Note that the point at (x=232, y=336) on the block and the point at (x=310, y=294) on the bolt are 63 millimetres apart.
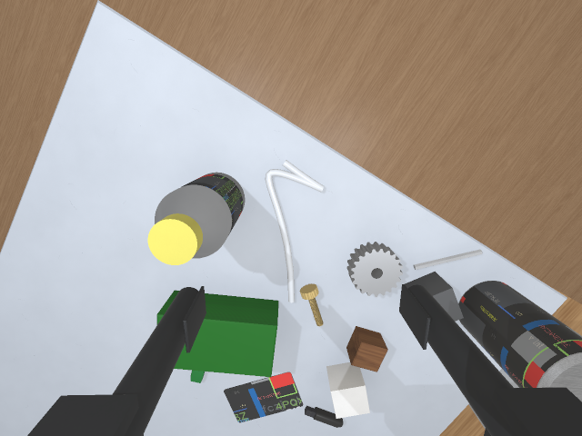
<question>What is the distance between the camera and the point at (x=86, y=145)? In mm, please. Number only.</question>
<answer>213</answer>
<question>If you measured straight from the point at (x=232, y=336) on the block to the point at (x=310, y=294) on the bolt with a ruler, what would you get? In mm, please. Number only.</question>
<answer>63</answer>
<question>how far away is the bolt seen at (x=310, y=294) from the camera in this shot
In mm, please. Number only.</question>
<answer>231</answer>
